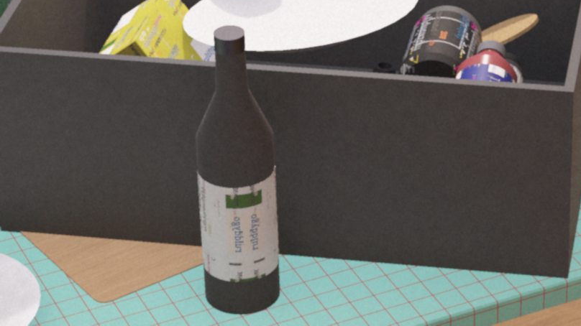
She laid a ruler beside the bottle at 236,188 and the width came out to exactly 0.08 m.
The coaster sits 2.85 m from the camera.
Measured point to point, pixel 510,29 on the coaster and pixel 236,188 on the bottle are 0.51 m apart.
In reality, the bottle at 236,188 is 0.08 m wide.
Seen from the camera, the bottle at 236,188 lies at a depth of 2.48 m.
